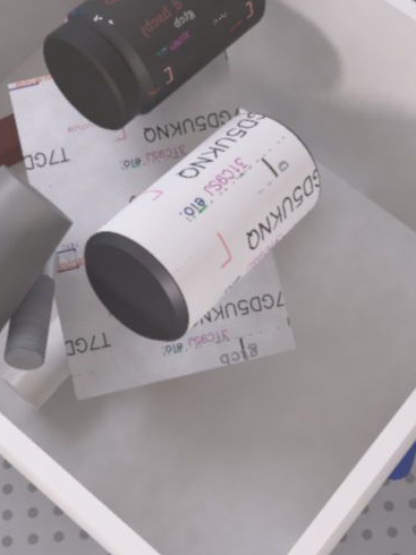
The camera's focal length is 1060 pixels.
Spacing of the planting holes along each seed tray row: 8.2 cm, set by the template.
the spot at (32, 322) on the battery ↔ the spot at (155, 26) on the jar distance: 17 cm.
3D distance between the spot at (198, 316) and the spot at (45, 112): 17 cm.
